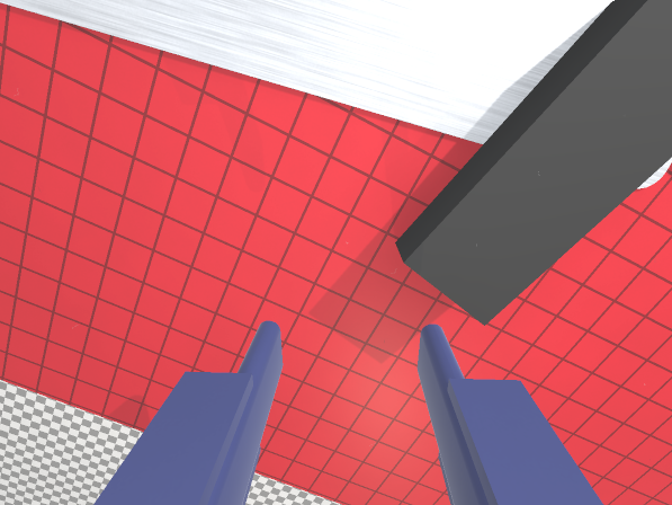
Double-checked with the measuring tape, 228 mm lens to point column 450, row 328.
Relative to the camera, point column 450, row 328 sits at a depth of 228 mm.
